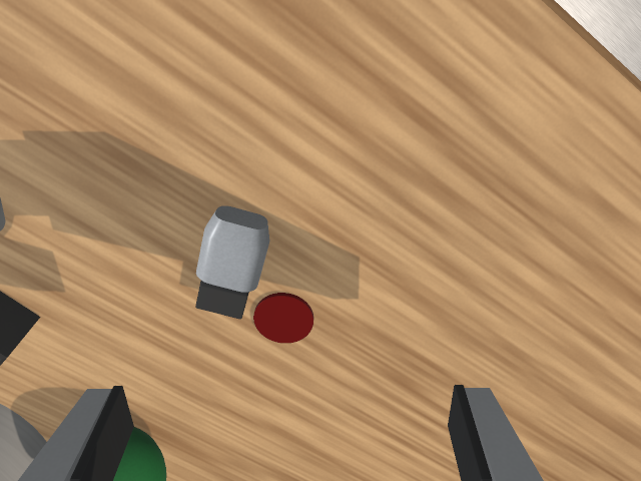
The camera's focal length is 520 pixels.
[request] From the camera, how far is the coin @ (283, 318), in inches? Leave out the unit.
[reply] 6.6
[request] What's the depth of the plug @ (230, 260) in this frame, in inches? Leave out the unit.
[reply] 5.7
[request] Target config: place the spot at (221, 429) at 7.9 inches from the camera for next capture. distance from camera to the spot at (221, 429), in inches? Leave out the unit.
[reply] 7.8
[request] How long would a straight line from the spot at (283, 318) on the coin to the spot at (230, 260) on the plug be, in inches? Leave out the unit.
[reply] 1.2
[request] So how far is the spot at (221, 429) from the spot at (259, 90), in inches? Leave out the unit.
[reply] 5
